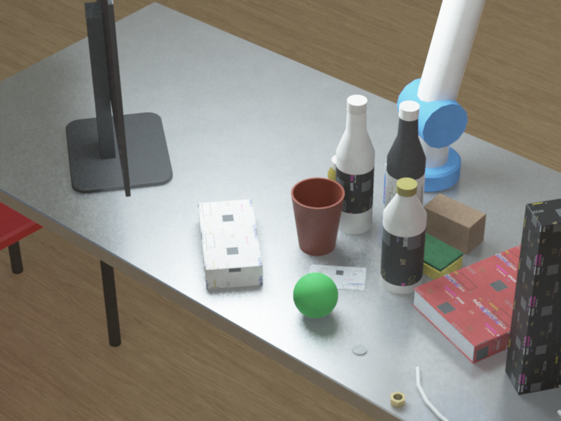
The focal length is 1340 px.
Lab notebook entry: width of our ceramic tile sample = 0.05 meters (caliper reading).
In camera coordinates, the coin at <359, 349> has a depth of 1.91 meters.
